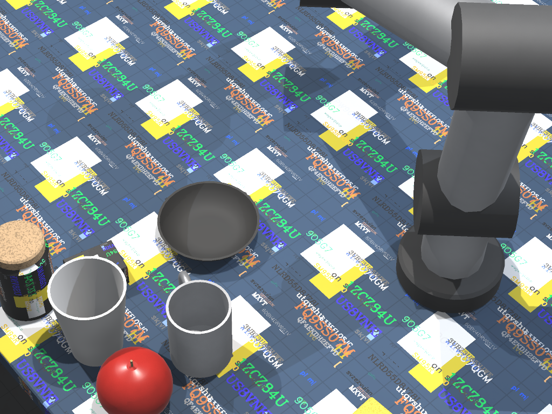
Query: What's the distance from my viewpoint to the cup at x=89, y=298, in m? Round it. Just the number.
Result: 1.3
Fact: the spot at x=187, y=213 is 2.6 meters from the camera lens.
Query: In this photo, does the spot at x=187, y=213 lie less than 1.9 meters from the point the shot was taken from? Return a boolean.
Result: false
